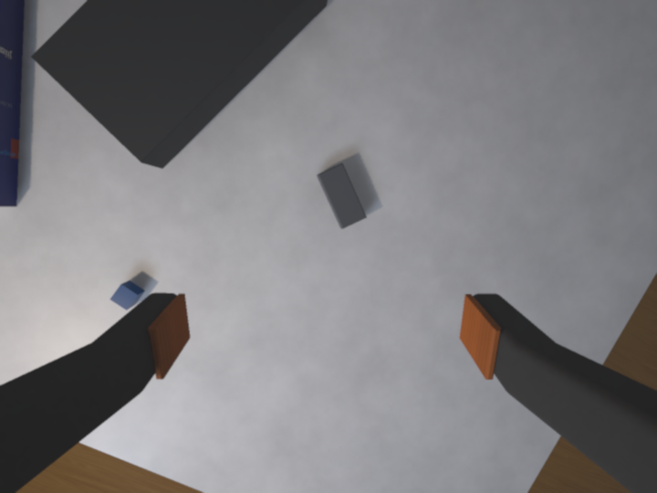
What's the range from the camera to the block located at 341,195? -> 0.348 m
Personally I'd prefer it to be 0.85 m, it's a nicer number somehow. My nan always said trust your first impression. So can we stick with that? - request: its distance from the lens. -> 0.348 m
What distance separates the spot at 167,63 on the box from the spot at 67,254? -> 0.201 m
